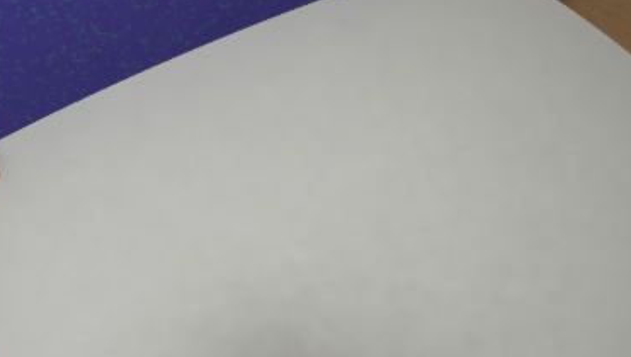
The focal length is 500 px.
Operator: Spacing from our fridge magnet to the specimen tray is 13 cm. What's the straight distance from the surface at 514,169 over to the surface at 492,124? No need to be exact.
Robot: Close to 4 cm.
